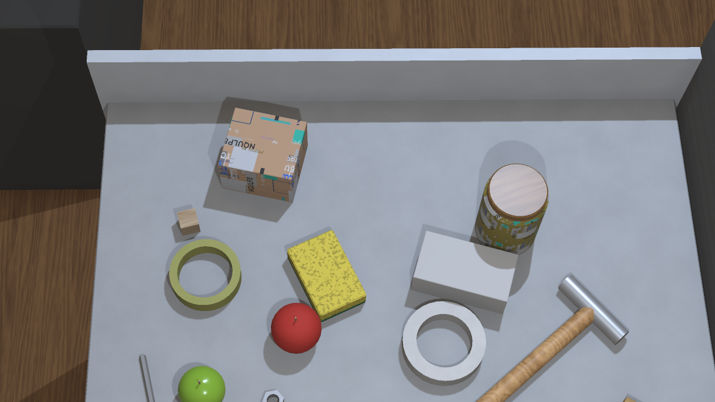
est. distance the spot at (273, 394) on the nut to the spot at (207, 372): 0.1 meters
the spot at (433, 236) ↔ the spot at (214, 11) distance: 1.48 meters
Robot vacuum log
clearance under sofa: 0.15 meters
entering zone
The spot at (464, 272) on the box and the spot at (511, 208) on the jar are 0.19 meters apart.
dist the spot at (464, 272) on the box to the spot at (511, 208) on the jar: 0.19 meters
